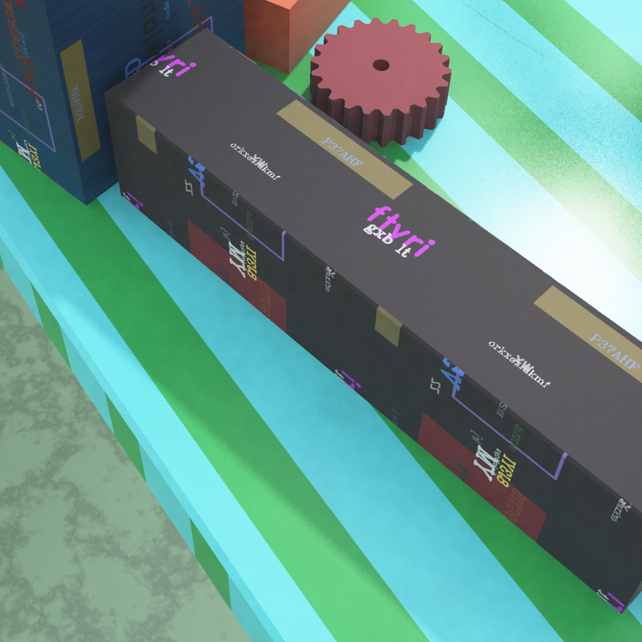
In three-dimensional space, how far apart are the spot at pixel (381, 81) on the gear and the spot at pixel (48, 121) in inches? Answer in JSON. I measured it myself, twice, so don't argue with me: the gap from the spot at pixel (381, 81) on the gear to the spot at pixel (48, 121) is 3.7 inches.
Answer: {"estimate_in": 3.7}
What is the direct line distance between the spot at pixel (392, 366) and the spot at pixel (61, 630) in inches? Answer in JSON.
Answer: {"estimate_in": 33.6}
